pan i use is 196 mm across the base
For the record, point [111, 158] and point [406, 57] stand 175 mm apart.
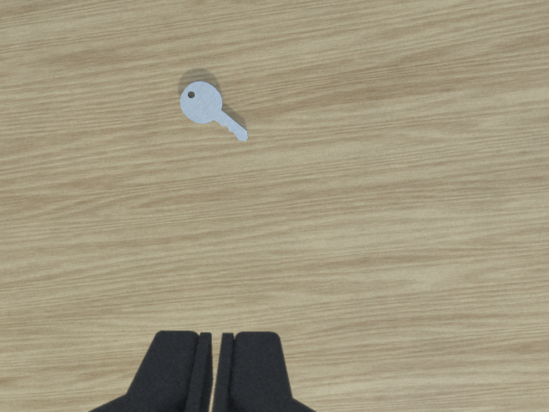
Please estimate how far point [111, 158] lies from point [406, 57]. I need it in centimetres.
17.5

